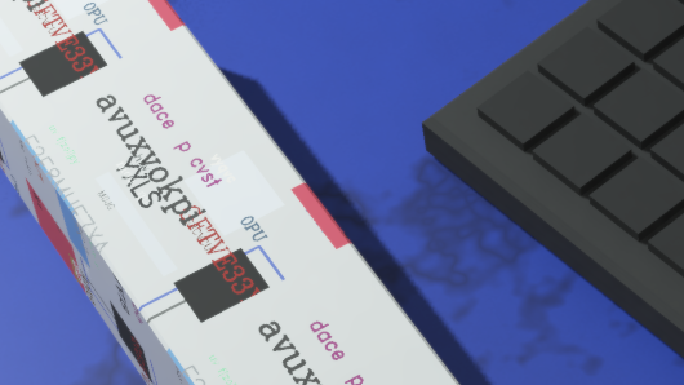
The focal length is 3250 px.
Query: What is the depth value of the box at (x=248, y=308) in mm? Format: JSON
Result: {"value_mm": 696}
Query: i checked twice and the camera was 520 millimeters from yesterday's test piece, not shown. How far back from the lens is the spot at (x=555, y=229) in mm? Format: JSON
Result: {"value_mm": 736}
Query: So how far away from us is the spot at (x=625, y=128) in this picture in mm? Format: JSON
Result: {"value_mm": 746}
